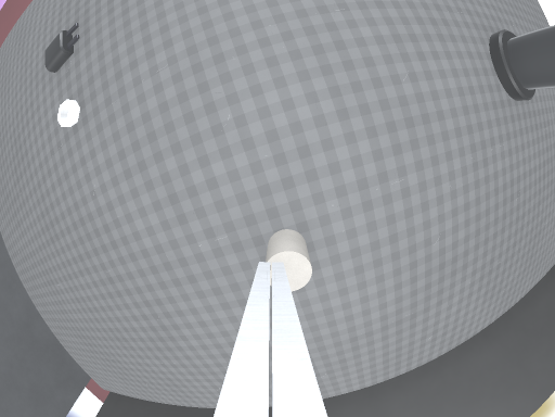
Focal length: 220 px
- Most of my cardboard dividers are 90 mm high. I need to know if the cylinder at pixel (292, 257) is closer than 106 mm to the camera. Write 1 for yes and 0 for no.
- 0
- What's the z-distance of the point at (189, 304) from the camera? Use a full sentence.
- Measured from the camera, the point at (189, 304) is 204 mm away.
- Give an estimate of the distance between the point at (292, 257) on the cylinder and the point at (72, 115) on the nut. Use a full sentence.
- Measured in 3D, the distance from the point at (292, 257) on the cylinder to the point at (72, 115) on the nut is 251 mm.
